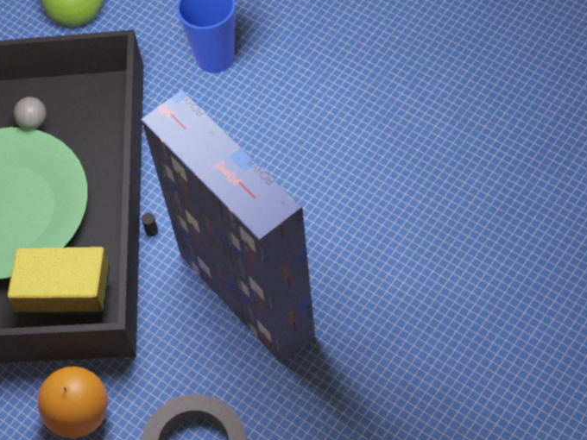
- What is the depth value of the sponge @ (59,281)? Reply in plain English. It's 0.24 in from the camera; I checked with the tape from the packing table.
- I think there's been a mix-up: it looks like 53.6 in, not 0.24 in.
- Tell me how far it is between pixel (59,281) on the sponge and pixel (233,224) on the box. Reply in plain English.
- roughly 11.1 in
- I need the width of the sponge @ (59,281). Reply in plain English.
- Roughly 2.9 in.
